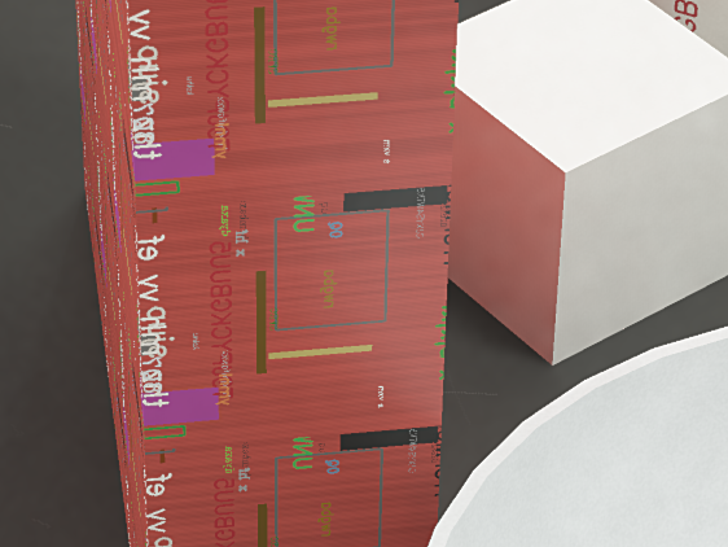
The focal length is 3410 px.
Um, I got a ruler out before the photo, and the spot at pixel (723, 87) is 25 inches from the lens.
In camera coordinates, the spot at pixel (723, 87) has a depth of 25 inches.
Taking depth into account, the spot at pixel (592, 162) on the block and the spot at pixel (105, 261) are 4 inches apart.
